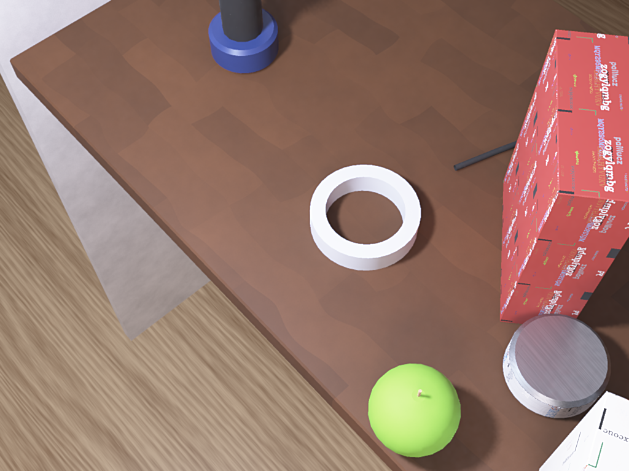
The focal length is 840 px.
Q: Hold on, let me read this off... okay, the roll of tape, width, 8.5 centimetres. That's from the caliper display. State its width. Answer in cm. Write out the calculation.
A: Real size: about 8.5 cm (as stated)
So the width is 8.5 cm.
